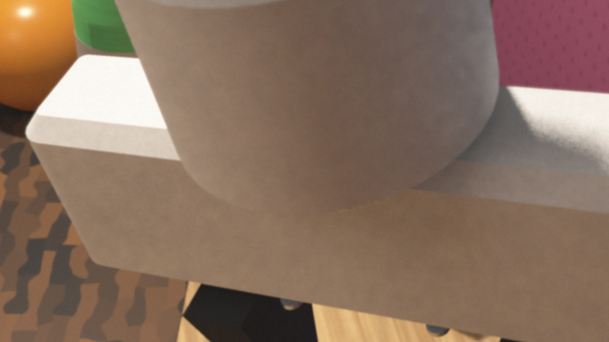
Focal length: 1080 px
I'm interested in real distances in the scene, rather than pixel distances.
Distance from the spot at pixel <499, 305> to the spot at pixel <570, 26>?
67.2 centimetres.

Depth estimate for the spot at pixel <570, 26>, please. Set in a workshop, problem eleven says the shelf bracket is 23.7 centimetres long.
84.1 centimetres.

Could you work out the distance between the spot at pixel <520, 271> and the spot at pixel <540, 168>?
2.3 centimetres.

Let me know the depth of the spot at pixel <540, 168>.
18.2 centimetres.

